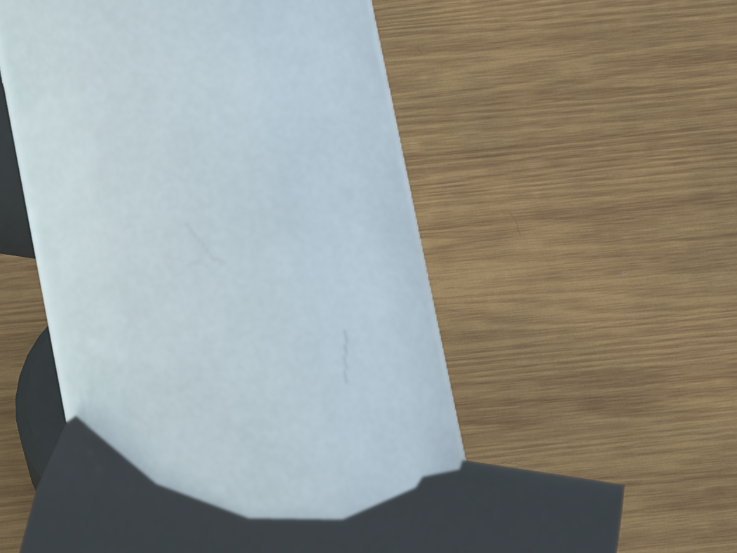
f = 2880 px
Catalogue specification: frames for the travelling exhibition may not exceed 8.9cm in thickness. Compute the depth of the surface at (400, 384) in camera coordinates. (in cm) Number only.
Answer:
36.2
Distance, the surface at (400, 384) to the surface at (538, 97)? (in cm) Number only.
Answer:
60.2
